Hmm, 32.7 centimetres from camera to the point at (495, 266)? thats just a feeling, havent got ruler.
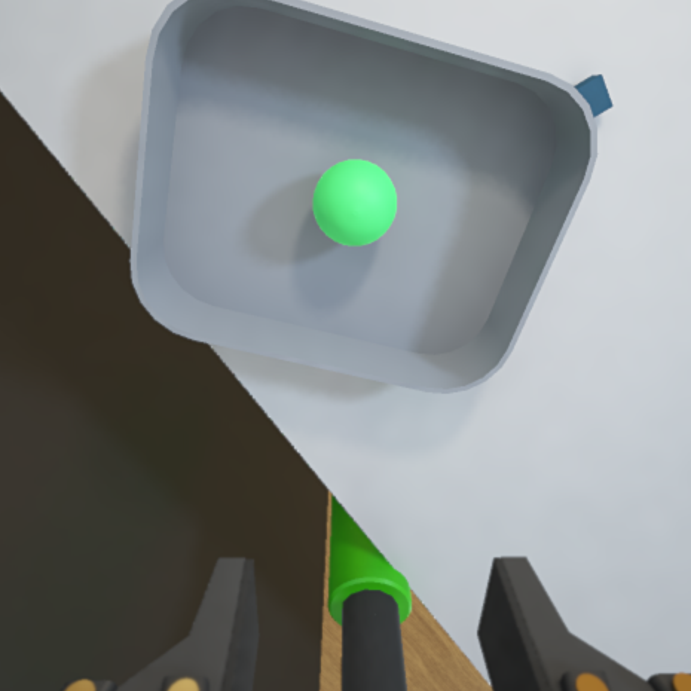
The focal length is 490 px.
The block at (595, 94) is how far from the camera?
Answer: Approx. 31.2 centimetres
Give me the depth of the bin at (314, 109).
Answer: Approx. 32.6 centimetres
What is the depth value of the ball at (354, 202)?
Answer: Approx. 30 centimetres
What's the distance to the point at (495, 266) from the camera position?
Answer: Approx. 37.8 centimetres
